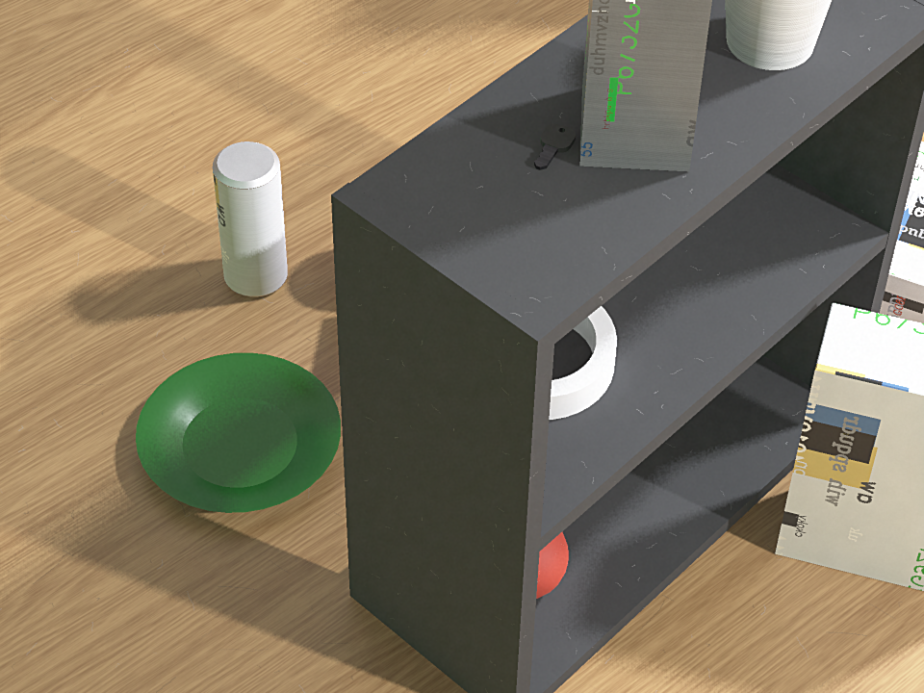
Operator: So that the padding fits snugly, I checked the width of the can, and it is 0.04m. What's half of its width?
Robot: 0.02m
